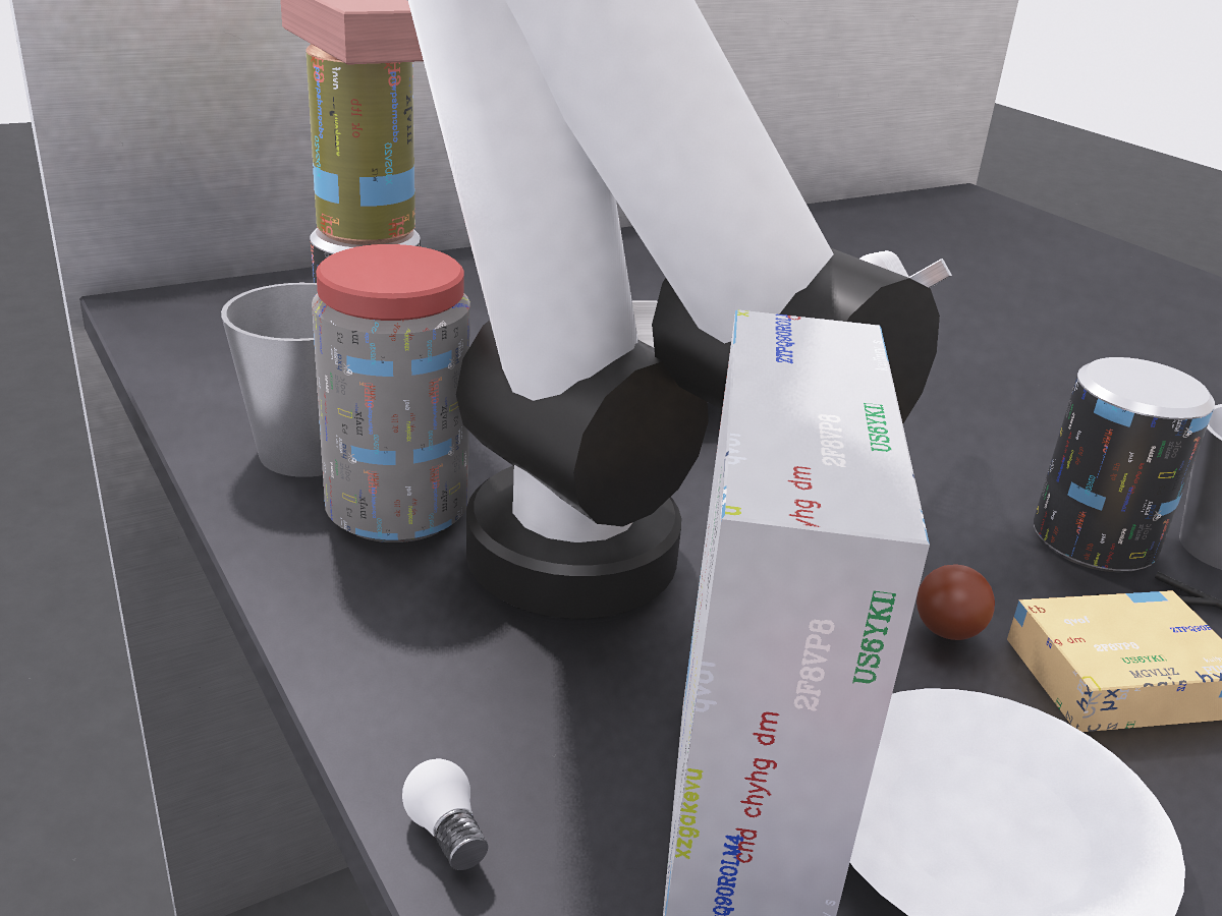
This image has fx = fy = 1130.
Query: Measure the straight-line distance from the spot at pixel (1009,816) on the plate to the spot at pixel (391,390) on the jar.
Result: ~361 mm.
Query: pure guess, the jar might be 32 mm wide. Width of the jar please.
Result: ~74 mm.
